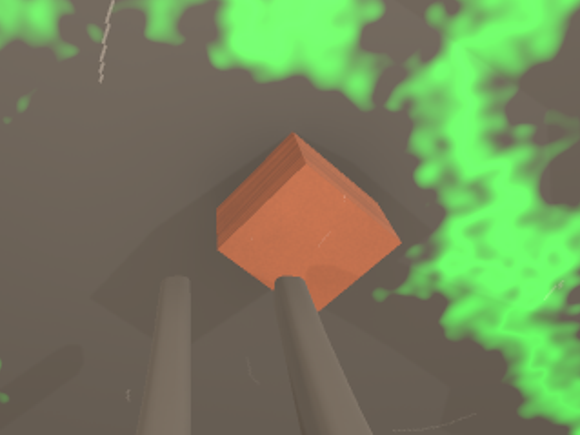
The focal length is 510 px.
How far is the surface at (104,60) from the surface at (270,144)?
Approx. 46 mm
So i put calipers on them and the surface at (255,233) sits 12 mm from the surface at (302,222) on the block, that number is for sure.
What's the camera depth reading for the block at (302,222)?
Approx. 131 mm
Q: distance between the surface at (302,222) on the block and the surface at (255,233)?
12 mm
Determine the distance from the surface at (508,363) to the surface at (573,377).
Approx. 24 mm
